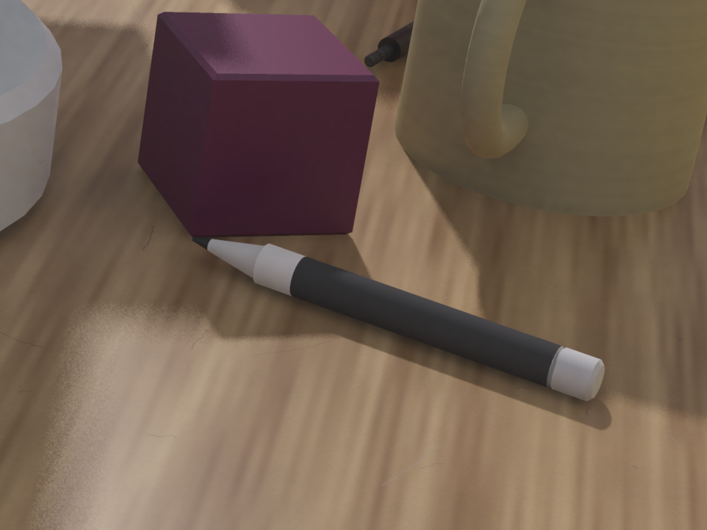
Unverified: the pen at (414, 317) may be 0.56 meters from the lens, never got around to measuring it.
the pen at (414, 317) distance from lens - 0.492 meters.
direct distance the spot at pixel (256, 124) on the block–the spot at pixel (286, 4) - 0.177 meters.
